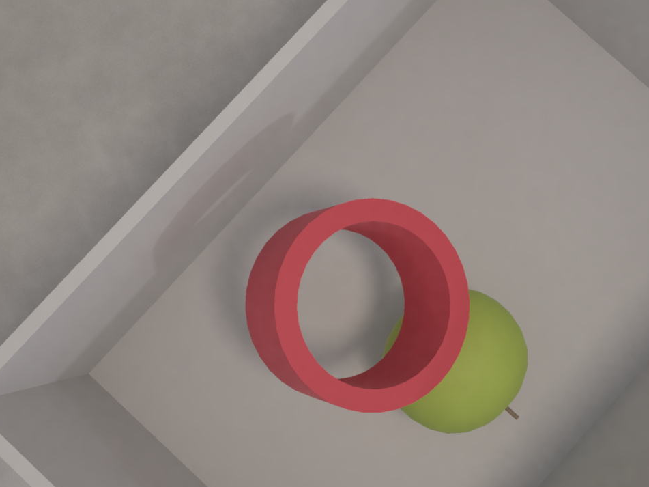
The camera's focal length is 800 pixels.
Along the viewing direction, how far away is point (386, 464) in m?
0.482
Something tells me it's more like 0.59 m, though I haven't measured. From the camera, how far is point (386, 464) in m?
0.482
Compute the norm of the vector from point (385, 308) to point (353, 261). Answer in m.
0.035
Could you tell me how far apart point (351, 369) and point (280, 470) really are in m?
0.074
